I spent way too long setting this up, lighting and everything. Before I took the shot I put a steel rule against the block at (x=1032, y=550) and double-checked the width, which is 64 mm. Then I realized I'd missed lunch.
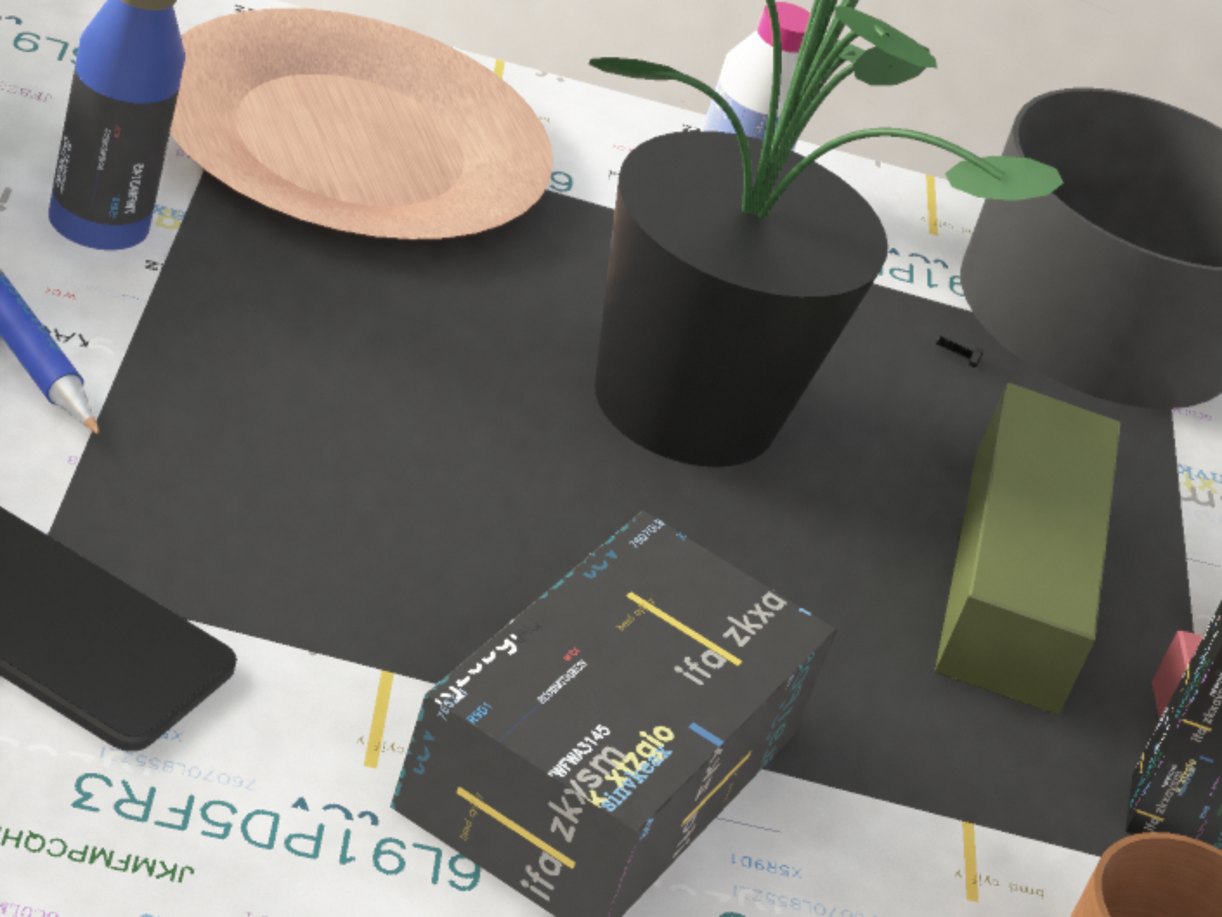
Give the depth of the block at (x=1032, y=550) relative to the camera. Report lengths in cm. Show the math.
Physical span ≈ 6.4 cm, as given
Endpoints: (960, 534), (1103, 562)
Span in pixels = √((1103 - 960)² + (562 - 534)²) = 146 px
Focal length ≈ 2870 px
Distance from the camera = focal length × physical span / span in pixels = 2870 × 6.4 / 146 = 125.8 cm
